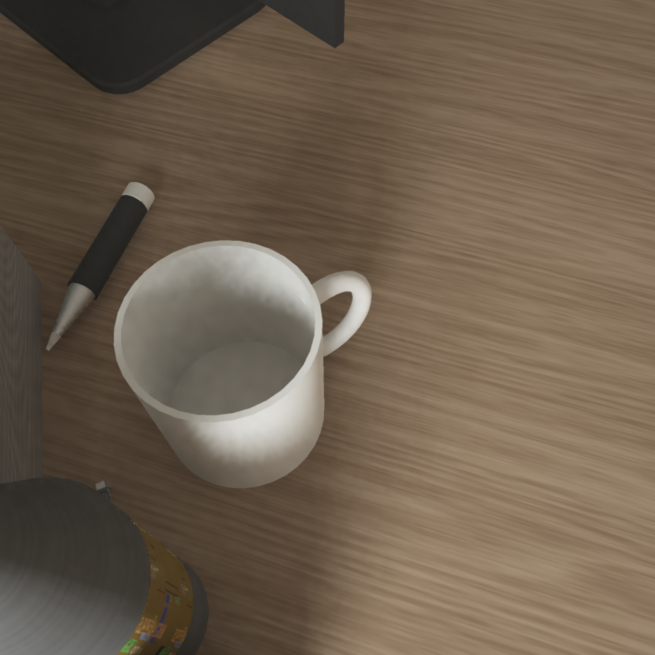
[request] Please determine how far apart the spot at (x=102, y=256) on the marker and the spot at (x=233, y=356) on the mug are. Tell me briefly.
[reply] It's about 103 mm.
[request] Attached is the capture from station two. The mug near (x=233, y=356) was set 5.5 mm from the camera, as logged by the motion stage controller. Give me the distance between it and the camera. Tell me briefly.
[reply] Roughly 375 mm. The 5.5 mm figure must have the wrong number or unit.
